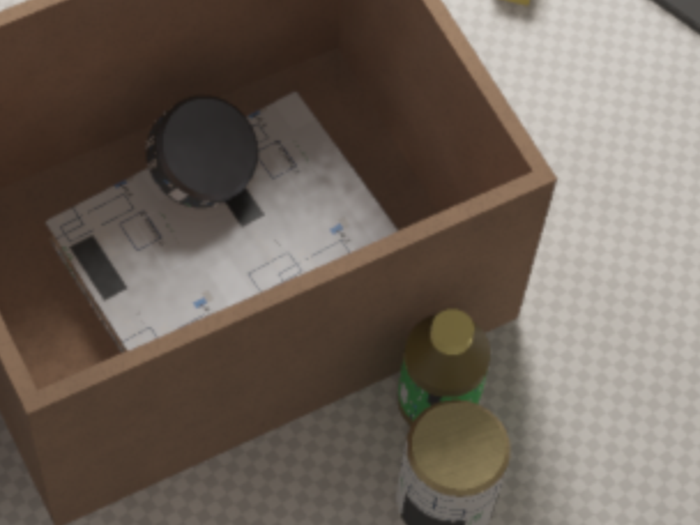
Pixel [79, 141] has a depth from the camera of 162 cm.
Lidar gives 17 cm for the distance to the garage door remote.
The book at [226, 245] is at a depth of 157 cm.
